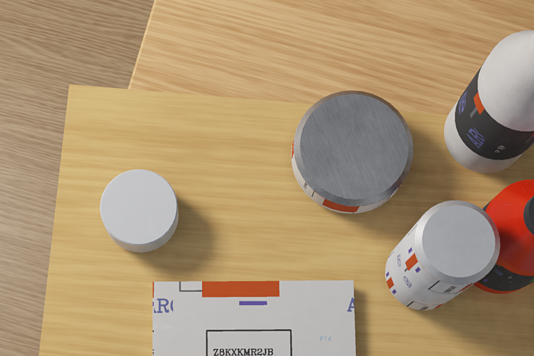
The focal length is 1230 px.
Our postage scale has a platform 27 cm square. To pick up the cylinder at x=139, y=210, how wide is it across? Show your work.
Distance from the camera ≈ 86.3 cm
Edge pixels: (100, 215), (177, 206)
Apparent span = √((177 − 100)² + (215 − 206)²) = 78 px
Real span = distance from the camera × apparent span ÷ focal length = 86.3 × 78 ÷ 1230 = 5.5 cm
